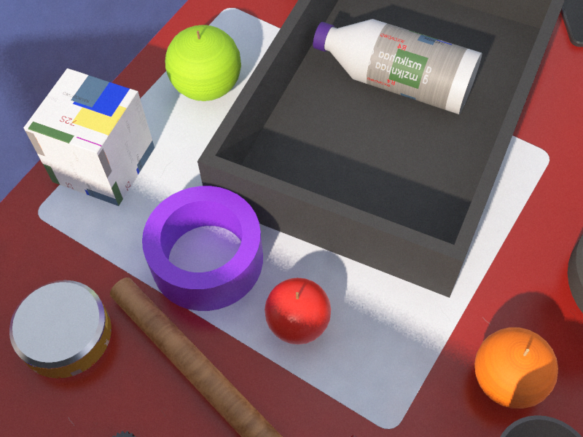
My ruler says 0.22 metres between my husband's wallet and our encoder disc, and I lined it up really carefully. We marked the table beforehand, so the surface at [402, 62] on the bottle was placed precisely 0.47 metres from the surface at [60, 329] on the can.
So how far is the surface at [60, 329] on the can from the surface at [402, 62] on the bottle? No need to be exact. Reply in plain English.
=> Straight-line distance, the surface at [60, 329] on the can to the surface at [402, 62] on the bottle: 0.47 metres.
